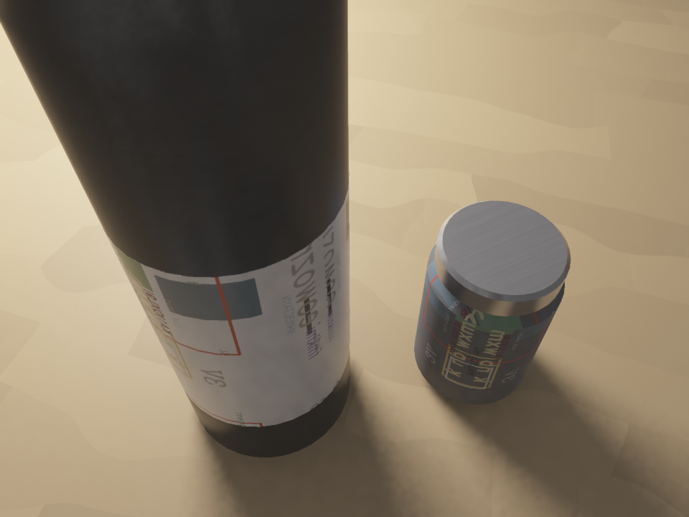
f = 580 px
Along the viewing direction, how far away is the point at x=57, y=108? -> about 14cm
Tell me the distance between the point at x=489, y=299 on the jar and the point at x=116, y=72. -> about 17cm
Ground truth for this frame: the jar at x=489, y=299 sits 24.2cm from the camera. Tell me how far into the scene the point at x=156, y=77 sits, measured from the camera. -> about 12.4cm
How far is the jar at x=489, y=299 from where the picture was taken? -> 24.2cm
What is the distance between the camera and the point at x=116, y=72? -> about 12.3cm
